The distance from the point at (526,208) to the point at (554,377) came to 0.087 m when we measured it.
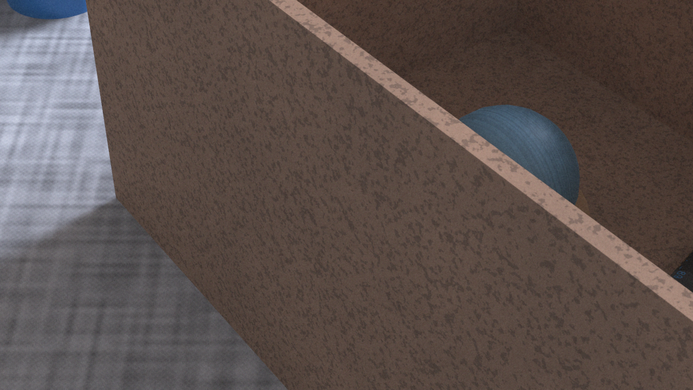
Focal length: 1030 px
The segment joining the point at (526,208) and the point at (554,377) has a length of 0.087 m.
